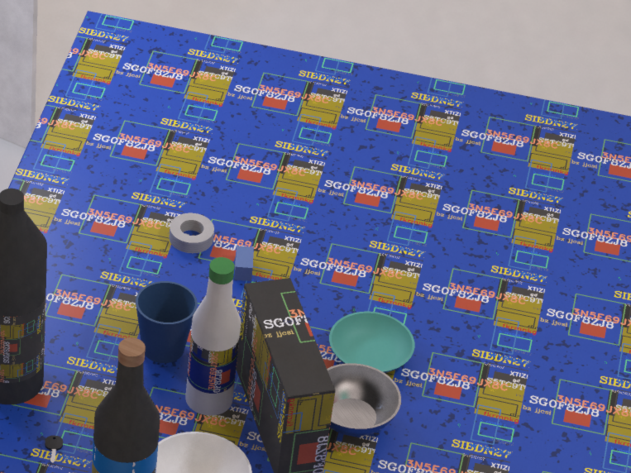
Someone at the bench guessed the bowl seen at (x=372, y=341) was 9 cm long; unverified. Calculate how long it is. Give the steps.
Distance from the camera ≈ 315.3 cm
Opposite edges: (331, 331), (414, 350)
Size in the image = sqrt((414 - 331)^2 + (350 - 331)^2) = 85 px
Focal length ≈ 2430 px
True size = distance from the camera * size in the image / focal length = 315.3 * 85 / 2430 = 11.0 cm
